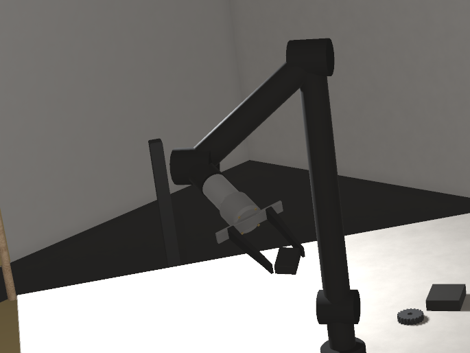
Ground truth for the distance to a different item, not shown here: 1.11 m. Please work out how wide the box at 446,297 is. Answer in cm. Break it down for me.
Distance from the camera: about 295.6 cm
Opposite edges: (427, 297), (464, 297)
Apparent span = 464 - 427 = 37 px
Focal length: about 1380 px
Actual span = distance from the camera * apparent span / focal length = 295.6 * 37 / 1380 = 7.9 cm
